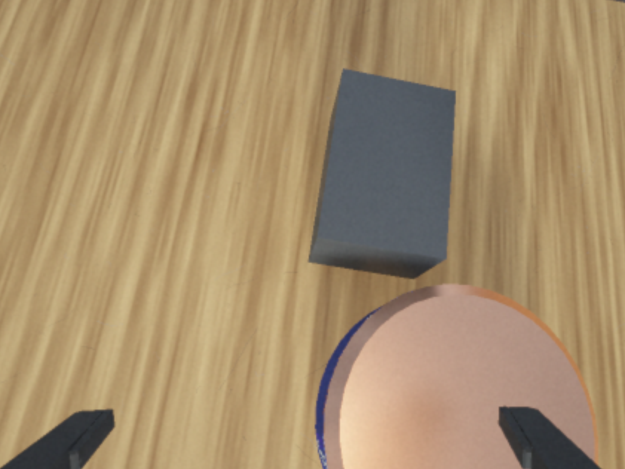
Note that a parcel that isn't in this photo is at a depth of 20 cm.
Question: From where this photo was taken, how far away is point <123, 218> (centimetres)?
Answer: 18.1 cm

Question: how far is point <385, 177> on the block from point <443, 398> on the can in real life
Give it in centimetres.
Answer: 7 cm

